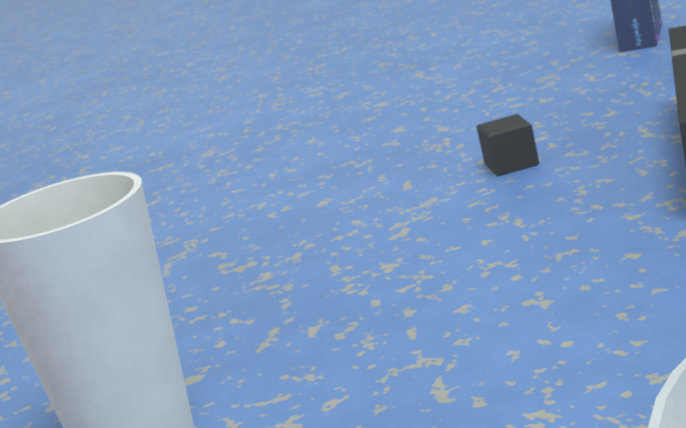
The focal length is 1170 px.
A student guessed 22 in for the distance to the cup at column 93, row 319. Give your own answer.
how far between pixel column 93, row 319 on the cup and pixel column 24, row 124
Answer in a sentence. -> I get 32.6 in.
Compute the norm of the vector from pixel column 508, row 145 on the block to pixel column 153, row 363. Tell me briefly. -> Just about 12.4 in.
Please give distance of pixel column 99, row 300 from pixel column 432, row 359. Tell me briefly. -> 6 in
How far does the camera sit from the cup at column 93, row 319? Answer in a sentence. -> It's roughly 17.6 in from the lens.
